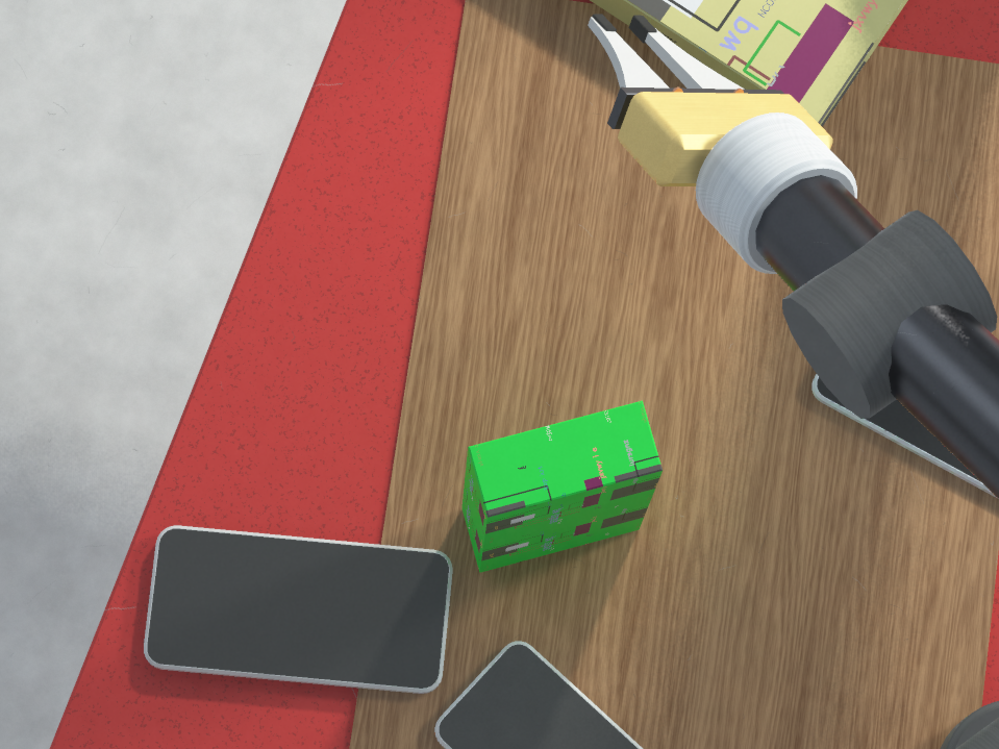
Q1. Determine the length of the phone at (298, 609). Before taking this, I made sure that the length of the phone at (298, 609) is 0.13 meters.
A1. 0.13 meters

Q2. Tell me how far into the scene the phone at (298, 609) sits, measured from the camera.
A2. 1.46 meters

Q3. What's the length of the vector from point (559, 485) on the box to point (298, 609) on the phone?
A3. 0.18 meters

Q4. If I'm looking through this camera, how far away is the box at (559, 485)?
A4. 1.34 meters

